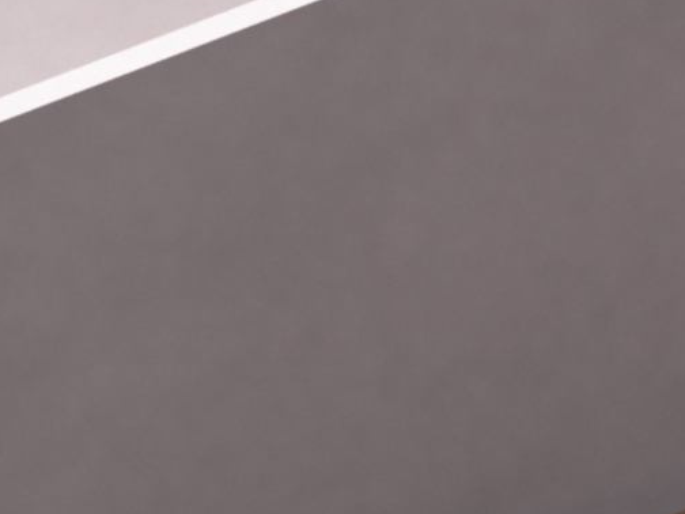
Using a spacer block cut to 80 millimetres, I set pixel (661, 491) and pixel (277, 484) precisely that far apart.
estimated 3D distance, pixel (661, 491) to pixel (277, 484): 80 millimetres
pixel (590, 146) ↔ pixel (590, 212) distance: 16 millimetres
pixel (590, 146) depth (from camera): 728 millimetres
